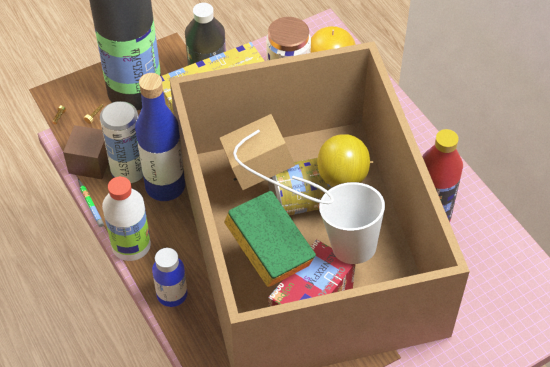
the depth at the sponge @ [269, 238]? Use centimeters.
139 cm
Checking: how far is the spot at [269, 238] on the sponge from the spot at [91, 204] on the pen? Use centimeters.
31 cm
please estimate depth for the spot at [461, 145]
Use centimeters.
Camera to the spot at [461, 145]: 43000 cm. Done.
It looks closer to 201 cm, so I'd double-check that 43000 cm.
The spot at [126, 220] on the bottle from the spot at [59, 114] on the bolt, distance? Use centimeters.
31 cm
